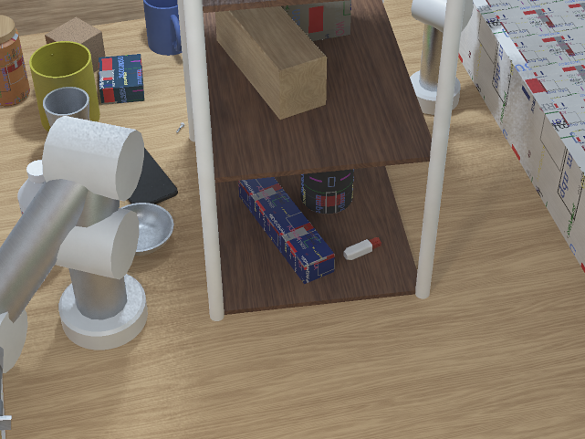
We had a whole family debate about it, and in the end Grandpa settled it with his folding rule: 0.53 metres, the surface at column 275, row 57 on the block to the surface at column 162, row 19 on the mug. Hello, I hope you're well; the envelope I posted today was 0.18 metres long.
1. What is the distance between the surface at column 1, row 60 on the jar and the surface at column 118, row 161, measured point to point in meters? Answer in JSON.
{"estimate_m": 0.53}
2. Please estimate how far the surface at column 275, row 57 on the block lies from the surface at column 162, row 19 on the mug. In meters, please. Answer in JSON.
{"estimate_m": 0.53}
